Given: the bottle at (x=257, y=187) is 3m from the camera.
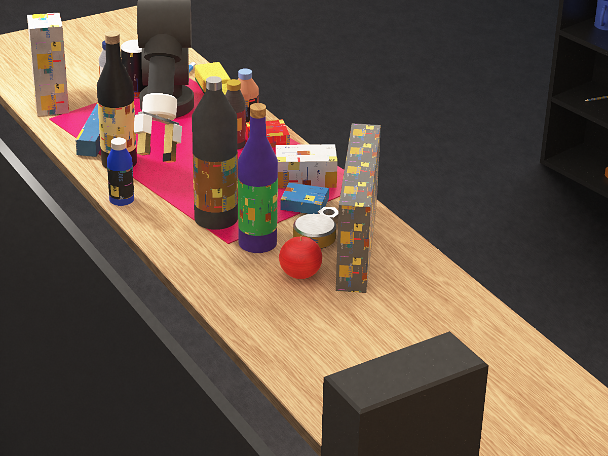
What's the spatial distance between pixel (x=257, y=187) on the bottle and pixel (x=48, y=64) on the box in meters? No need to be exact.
0.8
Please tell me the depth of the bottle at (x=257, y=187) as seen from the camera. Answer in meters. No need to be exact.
3
